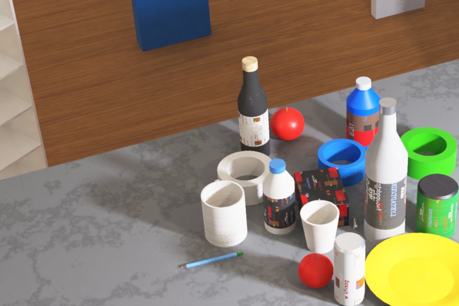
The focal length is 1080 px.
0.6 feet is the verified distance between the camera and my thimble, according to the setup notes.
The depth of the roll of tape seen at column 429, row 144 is 7.3 feet.
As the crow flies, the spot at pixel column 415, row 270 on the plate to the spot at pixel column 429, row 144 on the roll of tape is 1.2 feet.
